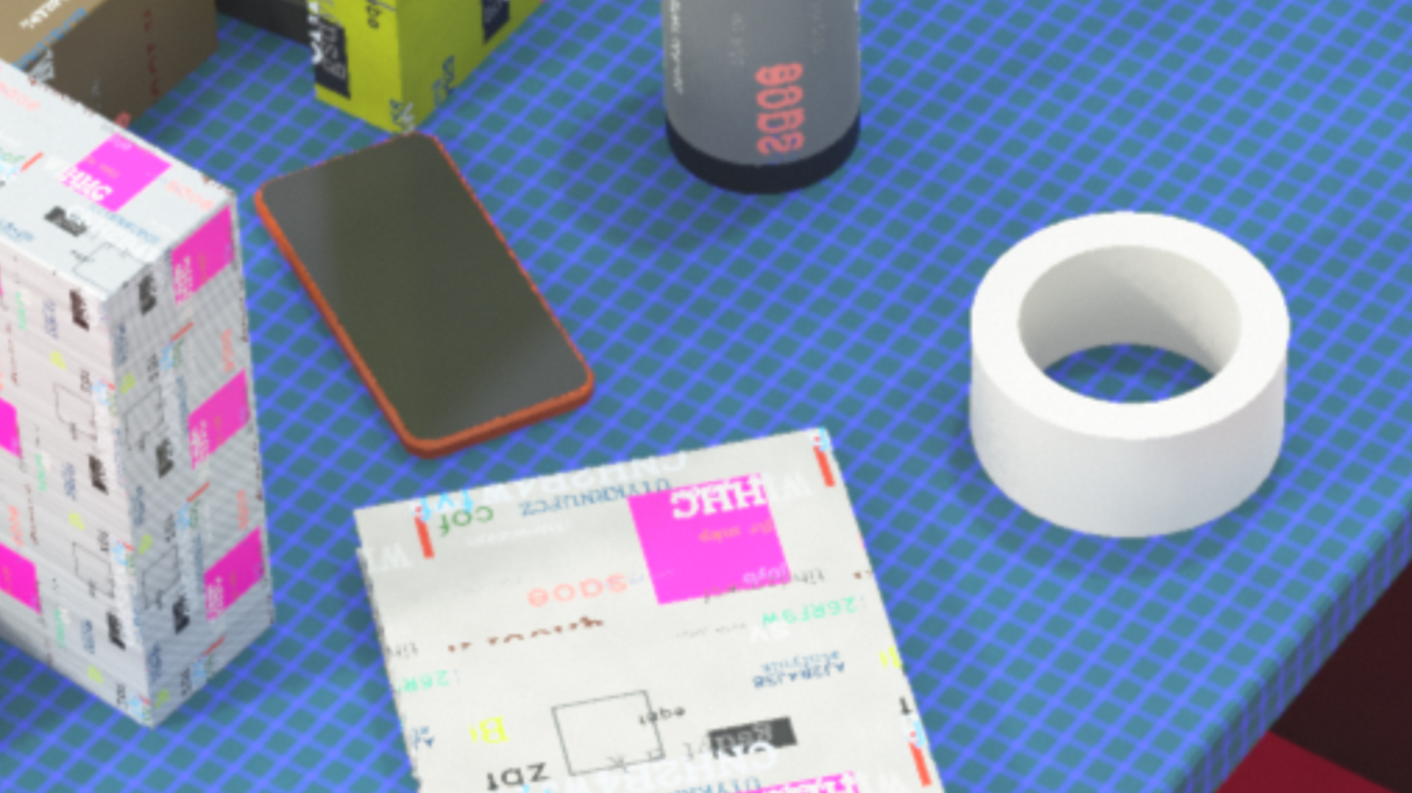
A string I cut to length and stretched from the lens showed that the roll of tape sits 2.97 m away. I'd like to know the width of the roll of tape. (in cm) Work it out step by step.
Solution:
Distance: about 297.0 cm, as given
Edges: (973, 375), (1285, 375)
Span in the image = 1285 - 973 = 312 px
Focal length: about 7310 px
Real span = distance * span in the image / focal length = 297.0 * 312 / 7310 = 12.7 cm
